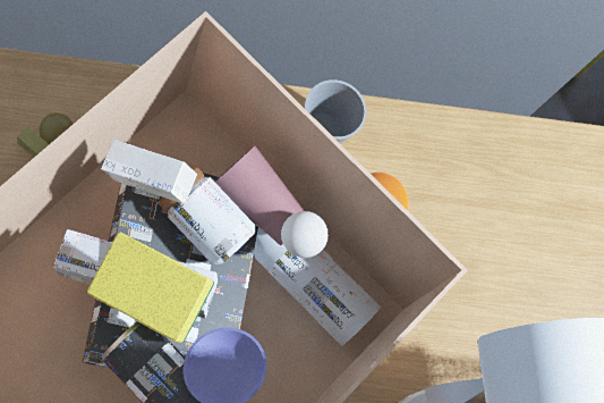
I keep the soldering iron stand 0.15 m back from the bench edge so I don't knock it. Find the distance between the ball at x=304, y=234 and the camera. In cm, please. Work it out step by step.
True size ≈ 5.0 cm
Opposite edges: (288, 218), (320, 250)
Size in the image = √((320 - 288)² + (250 - 218)²) = 45 px
Focal length ≈ 1140 px
Distance from the camera = focal length · true size / size in the image = 1140 · 5.0 / 45 = 126.7 cm
